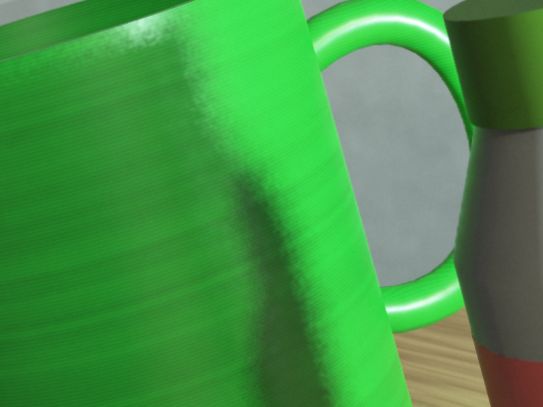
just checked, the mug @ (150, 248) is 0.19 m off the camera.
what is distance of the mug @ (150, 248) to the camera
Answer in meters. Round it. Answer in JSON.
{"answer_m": 0.19}
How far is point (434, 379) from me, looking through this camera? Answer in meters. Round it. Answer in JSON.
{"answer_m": 0.25}
